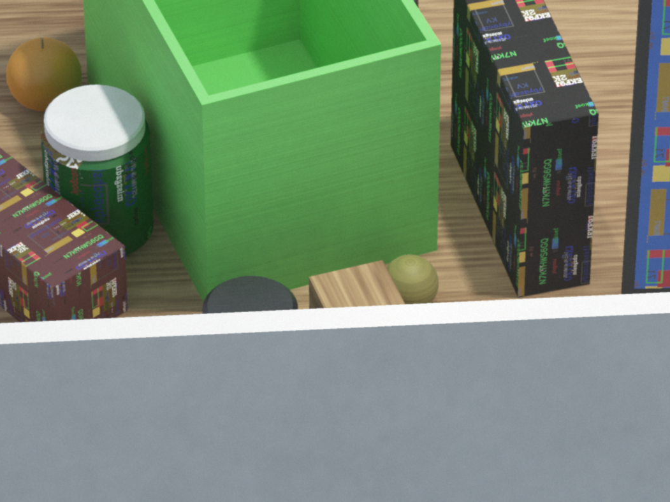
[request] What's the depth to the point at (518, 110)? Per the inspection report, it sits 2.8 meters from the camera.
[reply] It's 2.8 meters, as stated.
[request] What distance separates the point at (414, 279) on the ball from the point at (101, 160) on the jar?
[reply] I get 0.23 meters.
